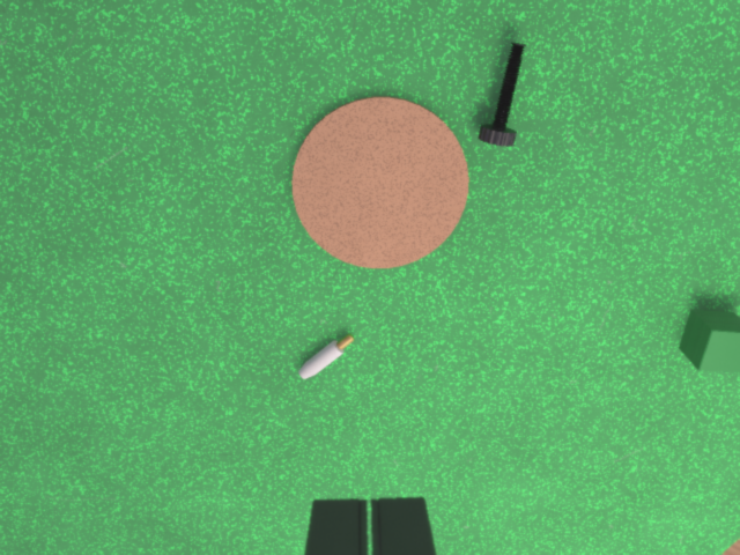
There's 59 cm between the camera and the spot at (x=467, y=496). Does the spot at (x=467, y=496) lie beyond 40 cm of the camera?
yes

